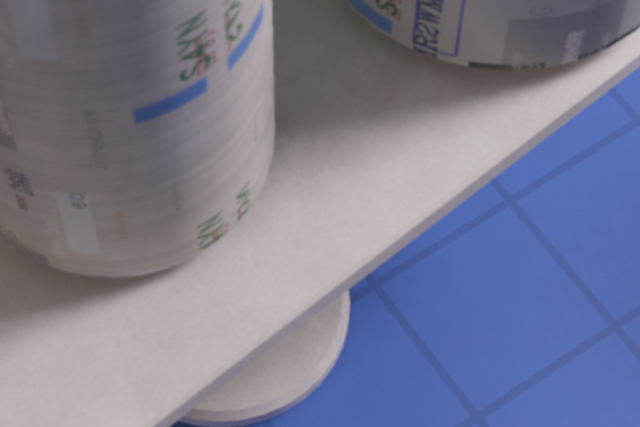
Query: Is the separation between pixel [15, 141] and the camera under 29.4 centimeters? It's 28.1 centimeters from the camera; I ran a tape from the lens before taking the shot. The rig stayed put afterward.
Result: Yes
